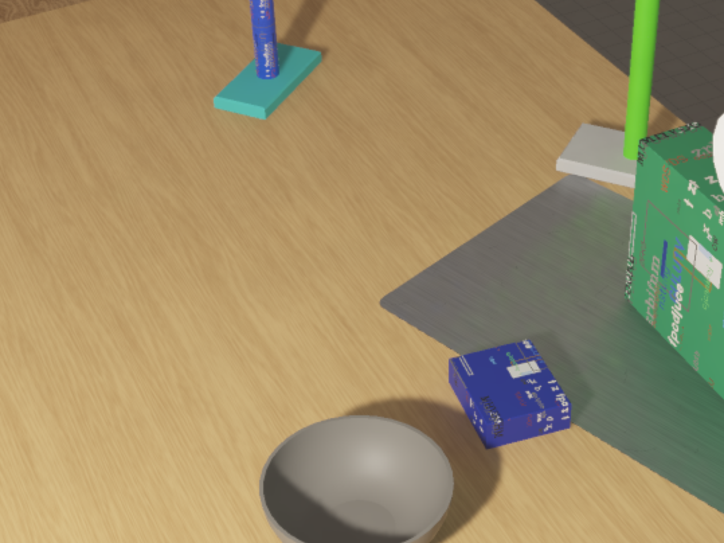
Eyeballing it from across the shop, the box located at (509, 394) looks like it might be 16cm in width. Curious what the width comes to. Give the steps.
Depth: about 119.0 cm
Edges: (462, 405), (557, 381)
Apparent span = sqrt((557 - 462)^2 + (405 - 381)^2) = 98 px
Focal length: about 1520 px
Physical span = depth * apparent span / focal length = 119.0 * 98 / 1520 = 7.7 cm
